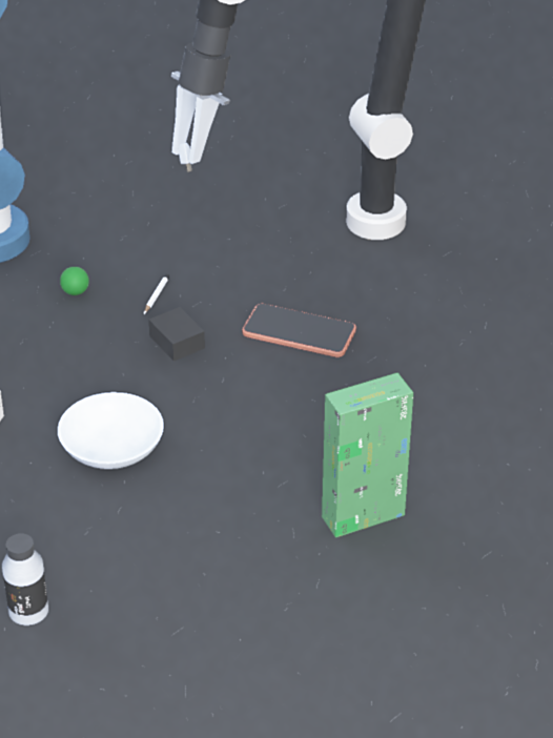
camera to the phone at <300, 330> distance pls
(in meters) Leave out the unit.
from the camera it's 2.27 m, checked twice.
2.27
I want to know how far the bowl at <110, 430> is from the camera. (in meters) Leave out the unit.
2.12
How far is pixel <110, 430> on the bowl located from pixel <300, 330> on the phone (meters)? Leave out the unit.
0.31
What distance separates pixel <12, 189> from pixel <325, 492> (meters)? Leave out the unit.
0.68
